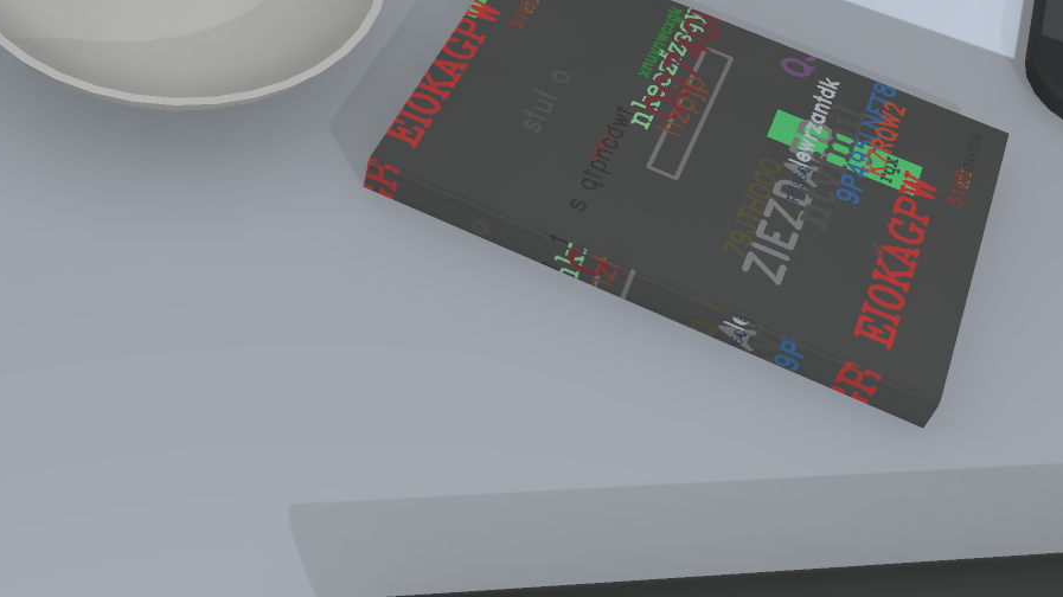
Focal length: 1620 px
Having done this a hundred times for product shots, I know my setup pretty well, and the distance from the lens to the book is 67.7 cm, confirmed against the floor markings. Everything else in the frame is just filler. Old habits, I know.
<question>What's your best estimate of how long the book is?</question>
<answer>24.1 cm</answer>
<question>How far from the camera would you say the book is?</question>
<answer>67.7 cm</answer>
